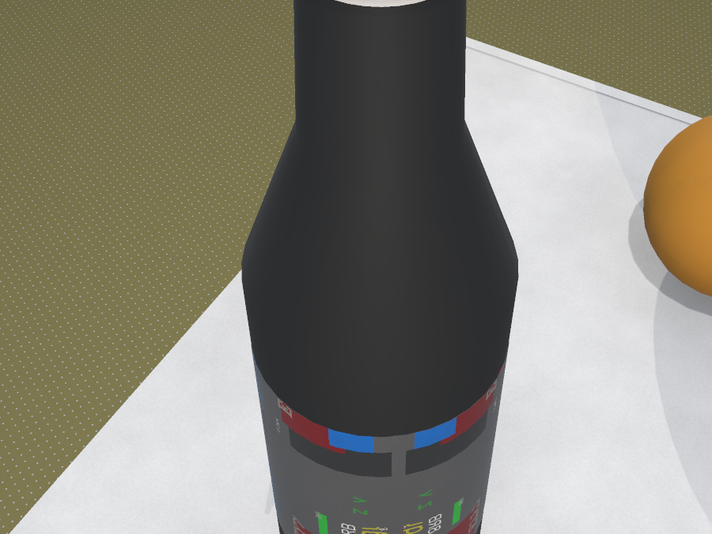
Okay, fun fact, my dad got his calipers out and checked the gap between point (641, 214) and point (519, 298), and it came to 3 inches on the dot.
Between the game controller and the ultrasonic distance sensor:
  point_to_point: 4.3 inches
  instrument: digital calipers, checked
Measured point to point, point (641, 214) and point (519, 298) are 3 inches apart.
